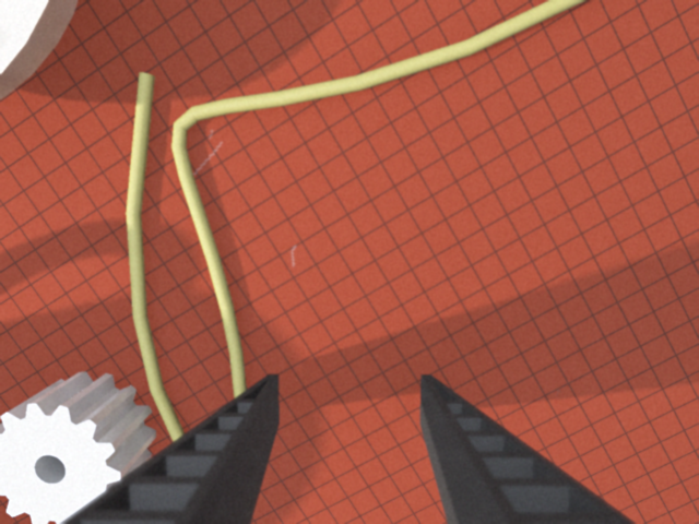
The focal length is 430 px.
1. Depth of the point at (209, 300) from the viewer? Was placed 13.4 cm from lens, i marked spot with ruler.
13.4 cm
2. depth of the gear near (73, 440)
11.9 cm
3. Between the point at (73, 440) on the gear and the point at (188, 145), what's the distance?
9 cm
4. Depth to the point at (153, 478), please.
7 cm
